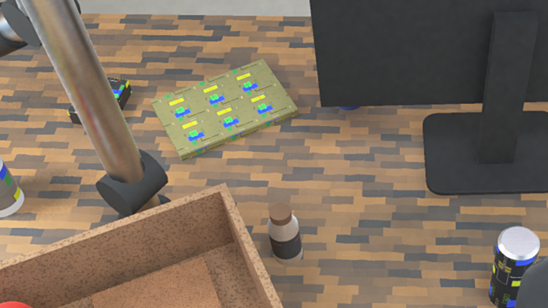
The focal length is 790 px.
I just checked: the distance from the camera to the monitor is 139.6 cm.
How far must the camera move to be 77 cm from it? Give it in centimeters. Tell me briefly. That comes to 62.6 cm.
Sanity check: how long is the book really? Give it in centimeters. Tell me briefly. 28.2 cm end to end.
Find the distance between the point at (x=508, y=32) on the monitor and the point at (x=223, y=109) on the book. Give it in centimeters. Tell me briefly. It comes to 70.2 cm.
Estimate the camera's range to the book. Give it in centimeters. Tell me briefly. The camera is 178 cm from the book.
